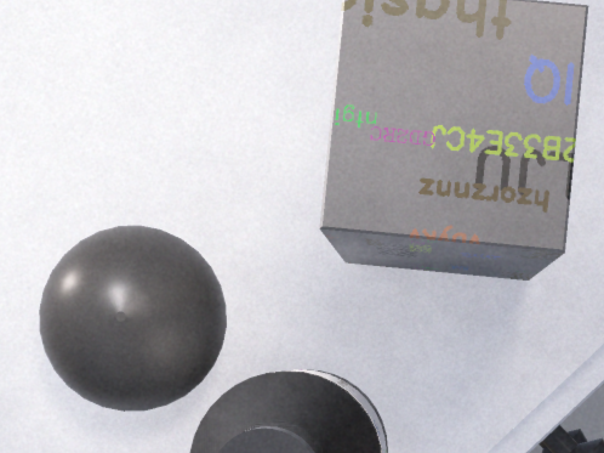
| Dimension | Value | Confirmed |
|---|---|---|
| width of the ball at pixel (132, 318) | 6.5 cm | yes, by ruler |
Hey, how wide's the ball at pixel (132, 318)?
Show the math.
Real size ~ 6.5 cm (as stated)
Answer: 6.5 cm
